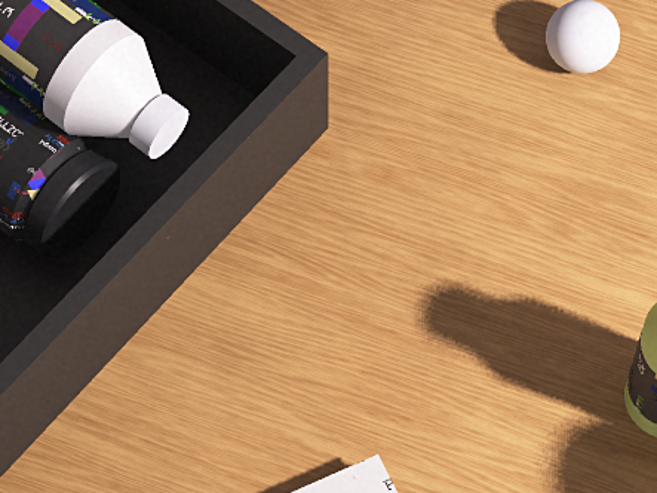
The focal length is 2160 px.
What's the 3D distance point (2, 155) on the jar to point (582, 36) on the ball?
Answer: Approximately 31 cm
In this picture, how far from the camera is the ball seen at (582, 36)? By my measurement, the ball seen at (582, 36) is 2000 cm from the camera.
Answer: I think there's been a mix-up: it looks like 114.1 cm, not 2000 cm.
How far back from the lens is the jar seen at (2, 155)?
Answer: Approximately 107.7 cm
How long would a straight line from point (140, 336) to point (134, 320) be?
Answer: Approximately 1.5 cm
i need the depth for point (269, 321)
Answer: Approximately 110.7 cm
